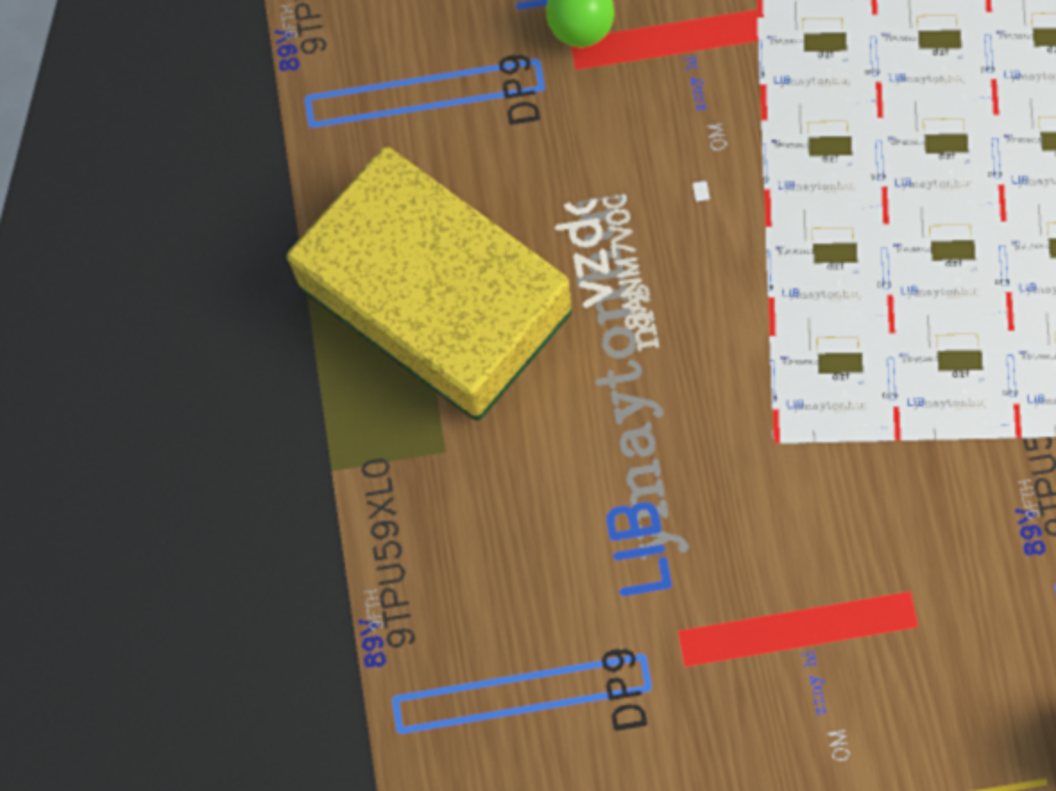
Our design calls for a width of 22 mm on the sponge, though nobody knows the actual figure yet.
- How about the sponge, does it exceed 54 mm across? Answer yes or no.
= yes
